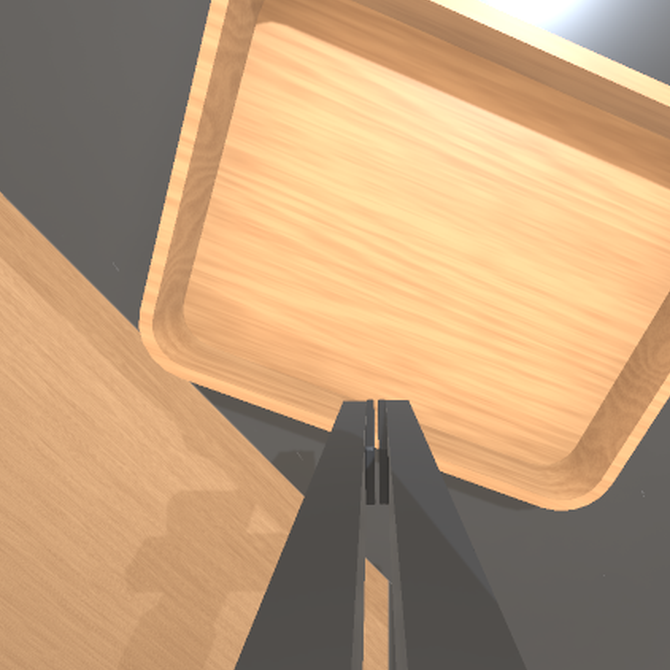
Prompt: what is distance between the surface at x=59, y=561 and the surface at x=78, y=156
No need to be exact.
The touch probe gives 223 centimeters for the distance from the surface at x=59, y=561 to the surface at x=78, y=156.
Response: 223 centimeters

